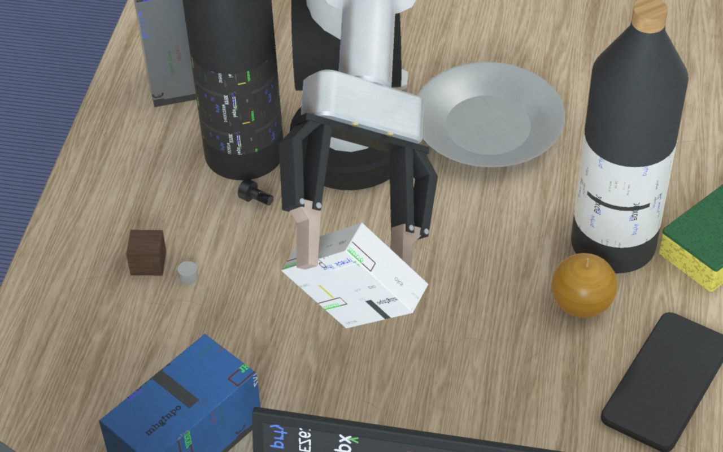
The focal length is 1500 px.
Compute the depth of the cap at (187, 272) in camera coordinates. Roughly 1515 mm
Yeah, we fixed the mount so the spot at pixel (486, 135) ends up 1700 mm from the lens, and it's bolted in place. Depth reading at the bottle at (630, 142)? Roughly 1422 mm
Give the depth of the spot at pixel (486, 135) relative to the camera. 1700 mm
